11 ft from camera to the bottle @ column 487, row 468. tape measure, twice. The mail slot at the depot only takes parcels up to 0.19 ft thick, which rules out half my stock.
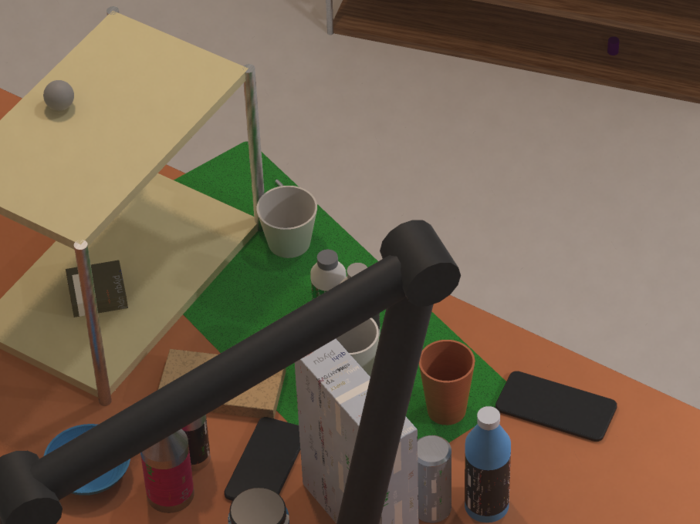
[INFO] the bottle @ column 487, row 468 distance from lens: 11 ft
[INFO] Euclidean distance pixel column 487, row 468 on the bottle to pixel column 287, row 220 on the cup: 2 ft
